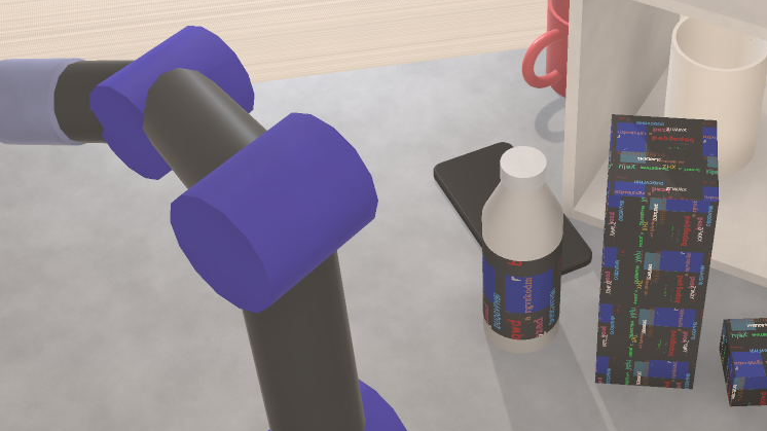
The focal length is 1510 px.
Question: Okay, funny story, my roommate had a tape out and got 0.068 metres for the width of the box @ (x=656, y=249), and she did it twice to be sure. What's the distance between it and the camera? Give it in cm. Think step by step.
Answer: Actual span = 6.8 cm (from the question)
Opposite edges: (602, 248), (710, 255)
Span in pixels = sqrt((710 - 602)**2 + (255 - 248)**2) = 108 px
Distance = focal length * actual span / span in pixels = 1510 * 6.8 / 108 = 95.1 cm
